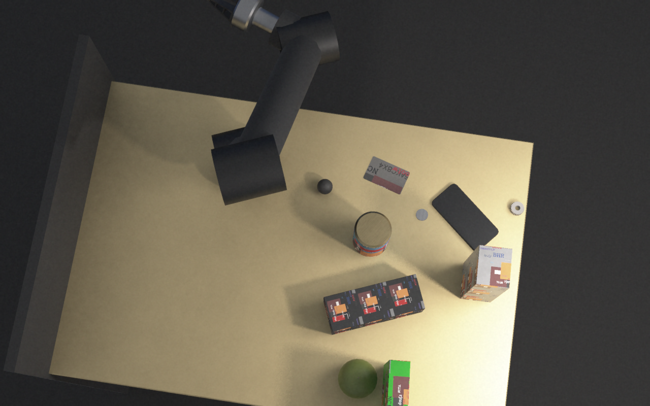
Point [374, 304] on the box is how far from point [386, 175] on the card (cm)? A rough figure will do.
29

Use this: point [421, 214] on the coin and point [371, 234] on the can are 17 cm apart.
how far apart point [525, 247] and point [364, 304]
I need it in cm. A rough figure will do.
110

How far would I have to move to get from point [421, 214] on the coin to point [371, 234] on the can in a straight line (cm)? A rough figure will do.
17

